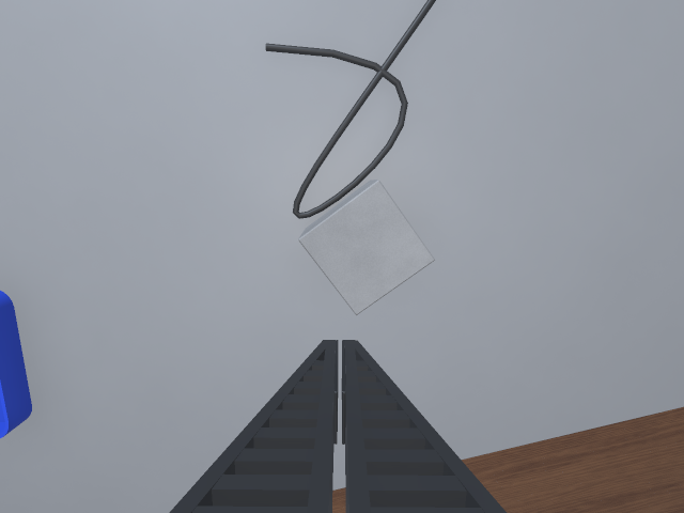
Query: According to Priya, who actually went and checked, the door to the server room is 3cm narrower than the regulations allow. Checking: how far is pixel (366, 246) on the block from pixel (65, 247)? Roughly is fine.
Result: 22cm
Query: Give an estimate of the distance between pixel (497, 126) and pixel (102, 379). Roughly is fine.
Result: 34cm
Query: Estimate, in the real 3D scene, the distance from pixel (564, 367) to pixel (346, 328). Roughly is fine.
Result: 17cm
